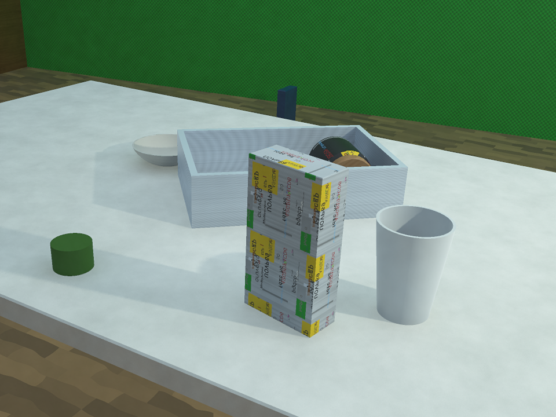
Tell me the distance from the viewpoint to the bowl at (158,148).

1.129m

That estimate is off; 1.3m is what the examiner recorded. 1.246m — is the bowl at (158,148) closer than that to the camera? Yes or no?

No

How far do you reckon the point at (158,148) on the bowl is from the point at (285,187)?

0.643m

